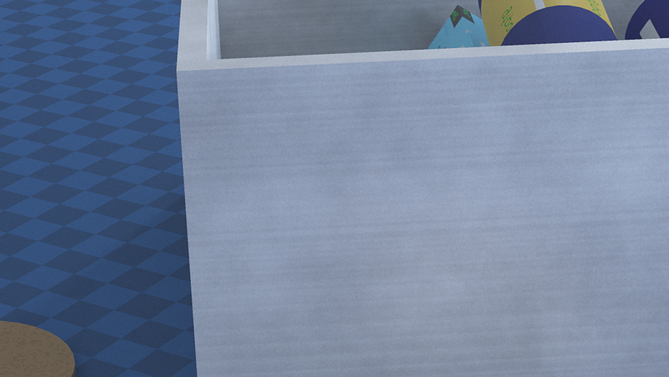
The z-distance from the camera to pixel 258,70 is 27.3 inches.
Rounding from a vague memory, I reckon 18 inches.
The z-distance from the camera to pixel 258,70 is 27.3 inches.
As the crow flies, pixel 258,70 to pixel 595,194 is 5.6 inches.
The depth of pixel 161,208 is 39.3 inches.
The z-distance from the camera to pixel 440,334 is 29.3 inches.
